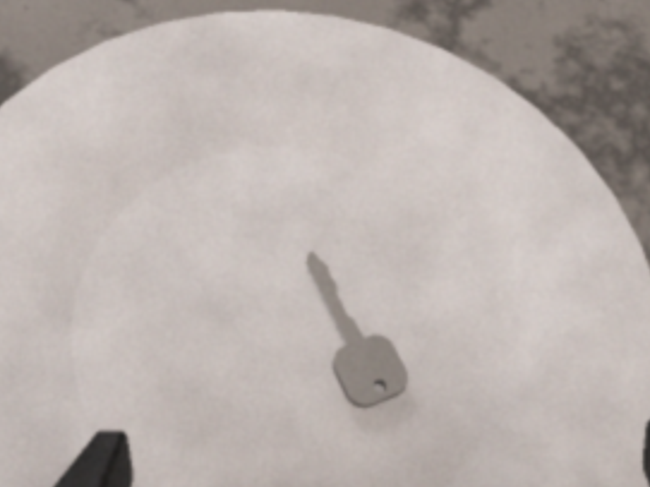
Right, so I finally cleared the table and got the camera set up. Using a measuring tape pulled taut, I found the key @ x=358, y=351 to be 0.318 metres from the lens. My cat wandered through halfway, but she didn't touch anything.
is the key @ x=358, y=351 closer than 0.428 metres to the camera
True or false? true
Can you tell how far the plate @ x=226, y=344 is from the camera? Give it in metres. 0.318 metres
